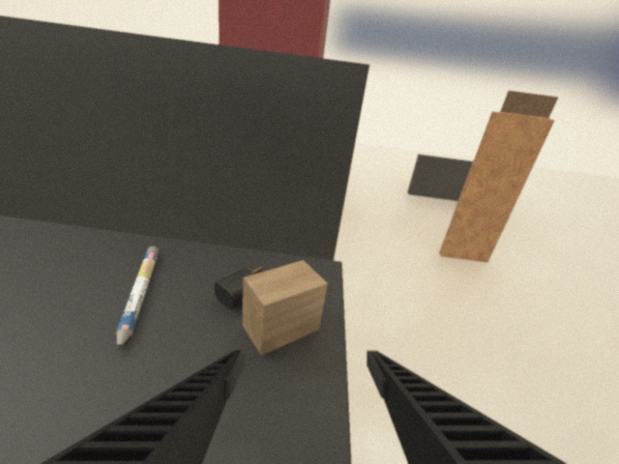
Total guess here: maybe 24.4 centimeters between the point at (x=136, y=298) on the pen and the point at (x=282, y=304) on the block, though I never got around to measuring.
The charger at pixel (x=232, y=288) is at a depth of 25.9 centimeters.
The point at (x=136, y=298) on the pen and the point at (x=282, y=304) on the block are 12.5 centimeters apart.
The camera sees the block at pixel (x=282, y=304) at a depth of 21.7 centimeters.
